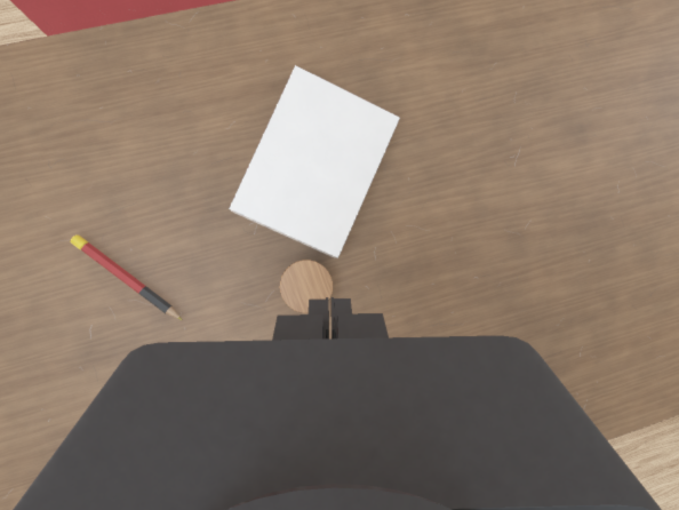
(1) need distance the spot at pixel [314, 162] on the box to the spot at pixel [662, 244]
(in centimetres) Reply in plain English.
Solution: The distance is about 39.7 centimetres.
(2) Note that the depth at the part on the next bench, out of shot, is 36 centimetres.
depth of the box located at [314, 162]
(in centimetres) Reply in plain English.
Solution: Looks like 38.3 centimetres.
